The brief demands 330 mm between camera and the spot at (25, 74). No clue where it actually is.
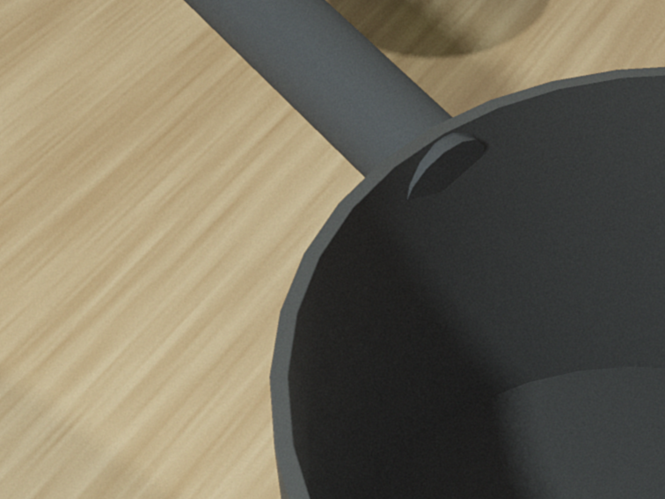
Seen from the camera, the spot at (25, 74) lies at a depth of 441 mm.
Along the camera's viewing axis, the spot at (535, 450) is 321 mm out.
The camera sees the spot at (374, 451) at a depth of 305 mm.
